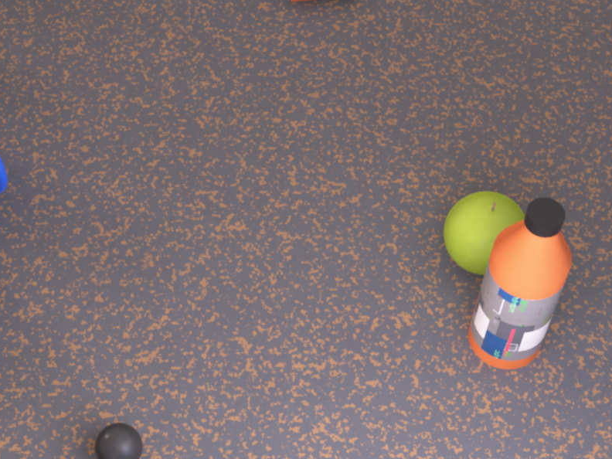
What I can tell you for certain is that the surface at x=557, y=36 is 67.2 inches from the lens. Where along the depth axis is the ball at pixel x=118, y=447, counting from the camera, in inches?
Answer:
Around 51.2 inches.
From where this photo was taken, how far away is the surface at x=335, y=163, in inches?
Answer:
Around 61.9 inches.
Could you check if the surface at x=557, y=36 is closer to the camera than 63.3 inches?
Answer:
Nope.
